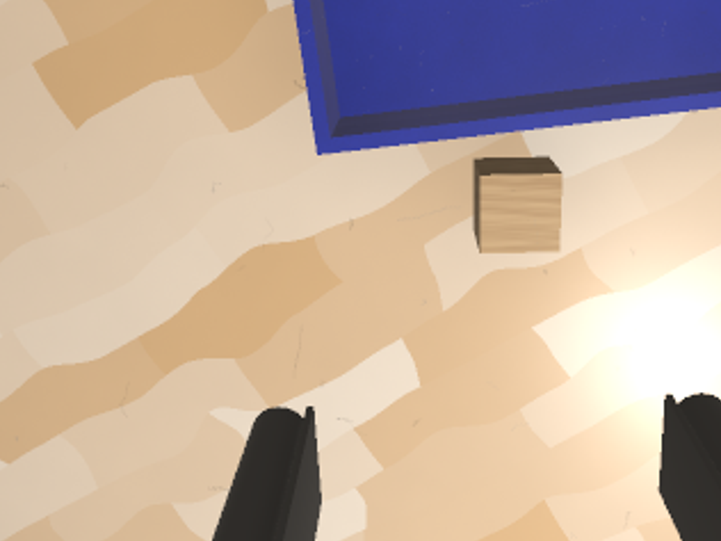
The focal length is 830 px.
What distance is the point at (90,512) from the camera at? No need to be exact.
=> 0.36 metres.
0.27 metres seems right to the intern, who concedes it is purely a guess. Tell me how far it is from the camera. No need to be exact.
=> 0.36 metres.
